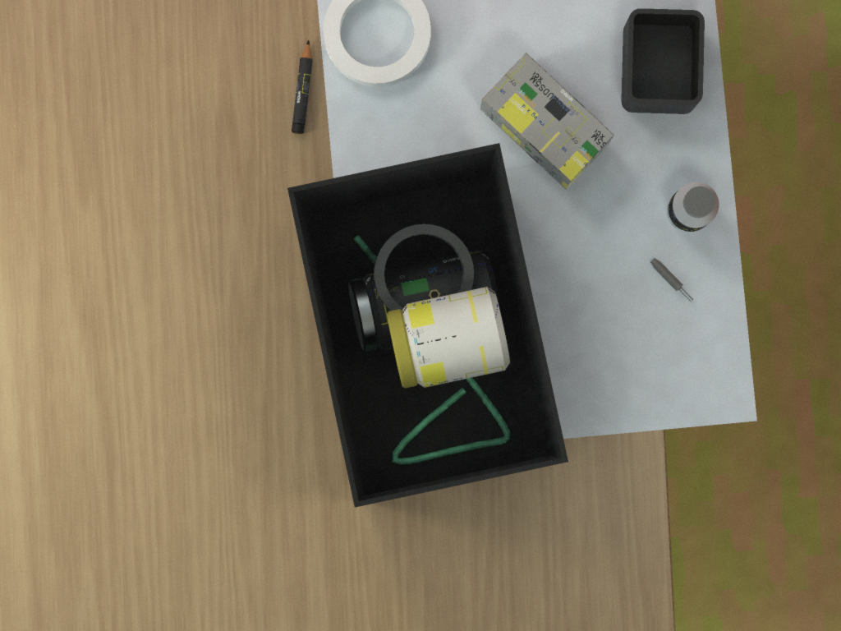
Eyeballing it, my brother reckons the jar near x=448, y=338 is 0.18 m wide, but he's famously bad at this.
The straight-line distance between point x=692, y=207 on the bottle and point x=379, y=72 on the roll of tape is 0.35 m.
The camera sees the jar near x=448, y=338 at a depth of 2.09 m.
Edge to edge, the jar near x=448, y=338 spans 0.1 m.
